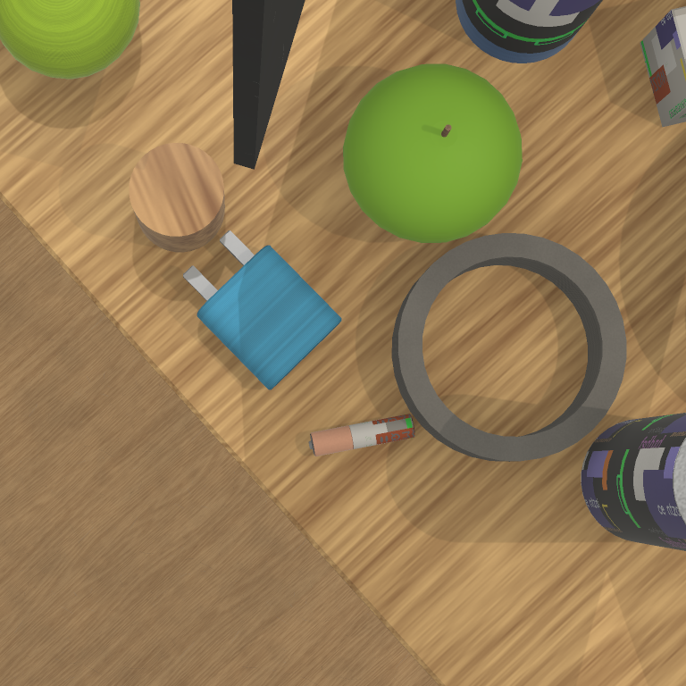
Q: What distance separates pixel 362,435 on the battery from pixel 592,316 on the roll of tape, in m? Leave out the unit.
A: 0.11
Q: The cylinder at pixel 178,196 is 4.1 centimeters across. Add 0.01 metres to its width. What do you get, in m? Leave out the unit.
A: 0.051
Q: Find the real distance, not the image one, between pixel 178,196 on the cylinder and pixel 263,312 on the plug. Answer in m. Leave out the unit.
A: 0.064
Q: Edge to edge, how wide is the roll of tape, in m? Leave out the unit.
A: 0.104
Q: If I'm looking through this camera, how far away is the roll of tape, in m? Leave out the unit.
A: 0.621
